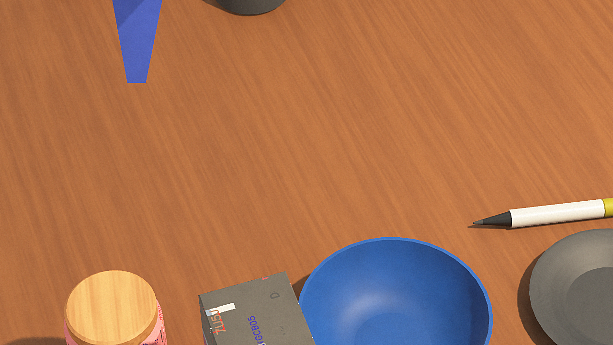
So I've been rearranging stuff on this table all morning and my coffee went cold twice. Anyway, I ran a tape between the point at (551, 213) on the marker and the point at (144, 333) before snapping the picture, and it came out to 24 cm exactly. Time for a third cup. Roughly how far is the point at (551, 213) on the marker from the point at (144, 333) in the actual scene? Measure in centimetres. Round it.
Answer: 24 cm
